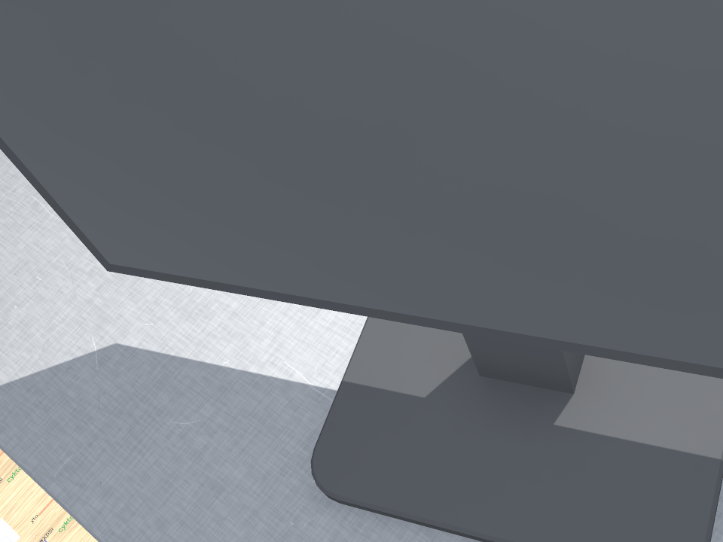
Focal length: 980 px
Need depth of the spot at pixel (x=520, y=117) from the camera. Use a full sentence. Seen from the camera, the spot at pixel (x=520, y=117) lies at a depth of 34.7cm.
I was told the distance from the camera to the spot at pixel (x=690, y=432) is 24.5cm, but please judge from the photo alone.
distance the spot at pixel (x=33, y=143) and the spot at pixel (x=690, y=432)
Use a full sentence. The segment joining the spot at pixel (x=33, y=143) and the spot at pixel (x=690, y=432) has a length of 36.8cm.
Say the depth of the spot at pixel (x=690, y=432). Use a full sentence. The z-distance from the camera to the spot at pixel (x=690, y=432) is 51cm.
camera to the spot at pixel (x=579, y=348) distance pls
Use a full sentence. Measured from the camera, the spot at pixel (x=579, y=348) is 47.5cm away.
